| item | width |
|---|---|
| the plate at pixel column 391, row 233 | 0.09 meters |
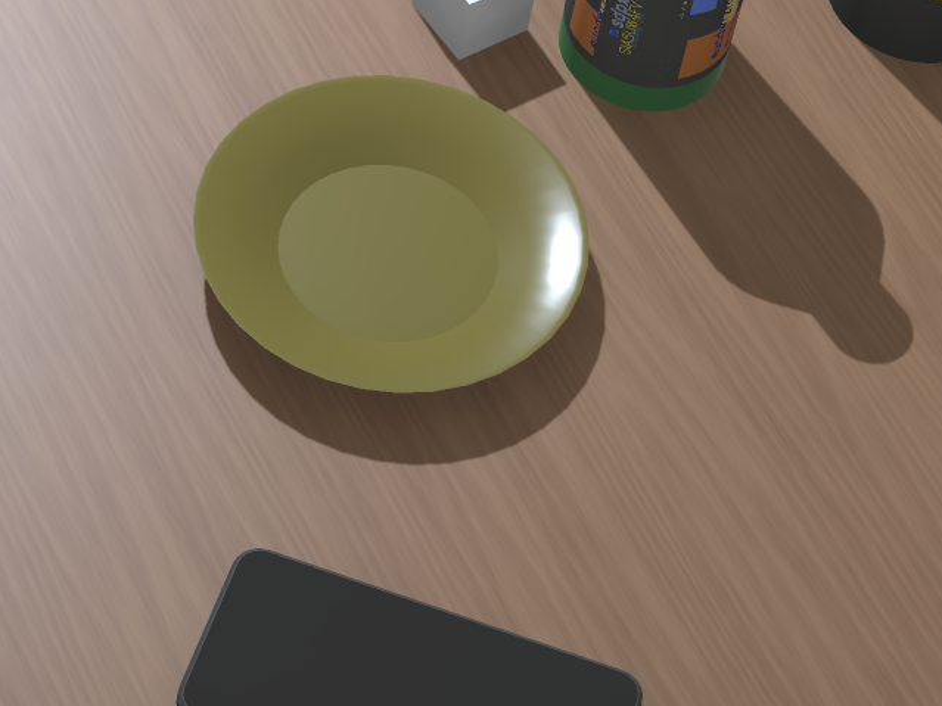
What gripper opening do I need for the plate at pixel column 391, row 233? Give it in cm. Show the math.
Real size = 9.0 cm (your figure)
Answer: 9.0 cm
